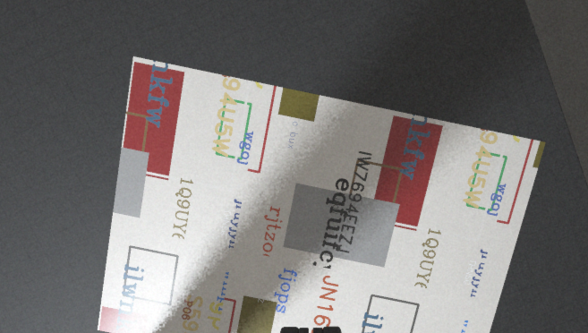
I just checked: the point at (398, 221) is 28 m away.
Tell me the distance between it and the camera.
It looks closer to 27.8 cm, so I'd double-check that 28 m.
